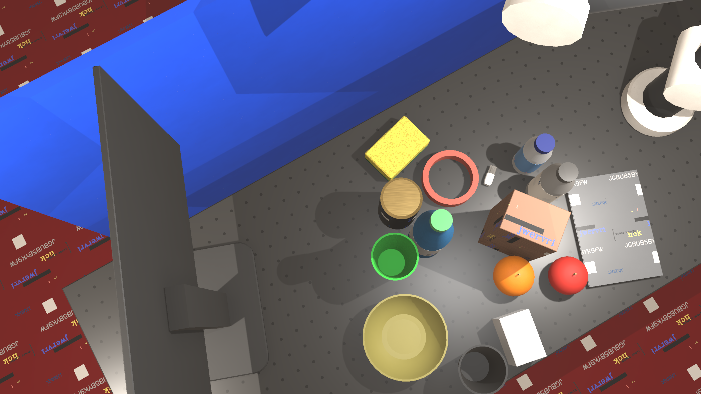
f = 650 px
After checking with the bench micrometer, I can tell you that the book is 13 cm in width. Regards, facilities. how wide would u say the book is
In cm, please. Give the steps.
Actual span = 13.0 cm (as stated)
No estimate is needed, so the answer is 13.0 cm.
